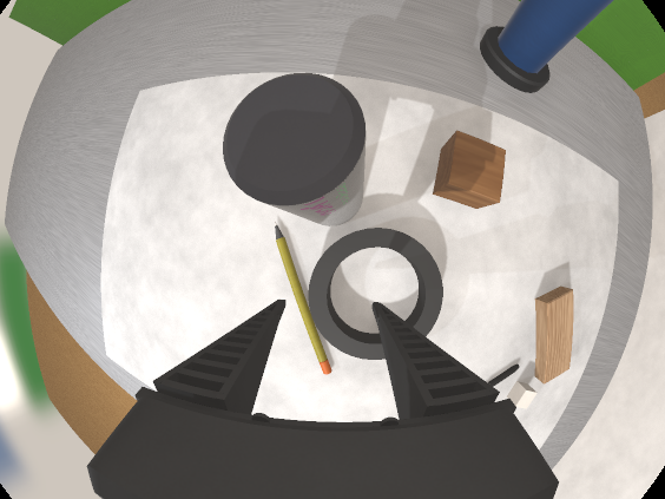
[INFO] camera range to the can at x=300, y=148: 75 mm
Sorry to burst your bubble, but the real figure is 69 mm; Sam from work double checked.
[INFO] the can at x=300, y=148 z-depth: 69 mm
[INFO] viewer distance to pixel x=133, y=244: 217 mm
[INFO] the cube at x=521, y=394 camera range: 160 mm
